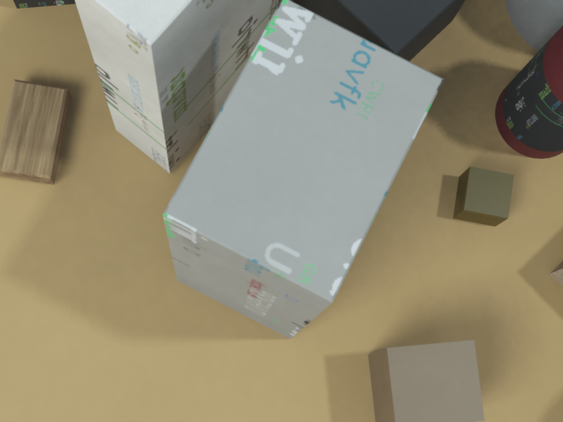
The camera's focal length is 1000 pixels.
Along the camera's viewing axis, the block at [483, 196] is 51 cm out.
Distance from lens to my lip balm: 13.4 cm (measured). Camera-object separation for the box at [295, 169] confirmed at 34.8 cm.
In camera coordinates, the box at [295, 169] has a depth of 34.8 cm.
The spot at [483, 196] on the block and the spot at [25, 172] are 23.1 cm apart.
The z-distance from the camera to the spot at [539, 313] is 52.3 cm.
